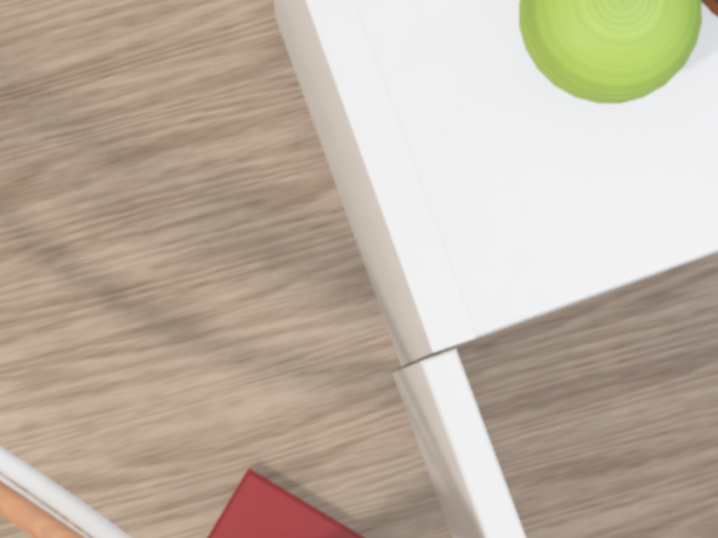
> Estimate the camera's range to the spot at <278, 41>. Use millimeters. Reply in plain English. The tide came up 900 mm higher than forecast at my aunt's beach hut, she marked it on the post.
The z-distance from the camera to the spot at <278, 41> is 1051 mm.
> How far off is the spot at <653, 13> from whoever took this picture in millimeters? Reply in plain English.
Relative to the camera, the spot at <653, 13> sits at a depth of 722 mm.
